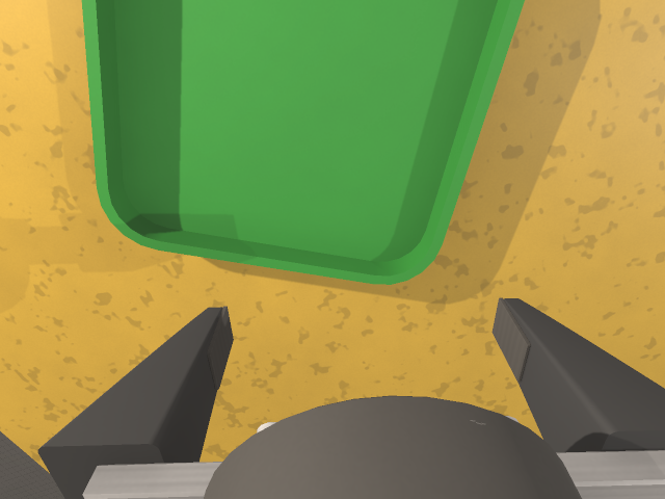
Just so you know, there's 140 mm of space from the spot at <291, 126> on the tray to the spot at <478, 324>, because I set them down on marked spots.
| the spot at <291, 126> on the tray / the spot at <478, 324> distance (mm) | 140 |
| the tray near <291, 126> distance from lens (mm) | 172 |
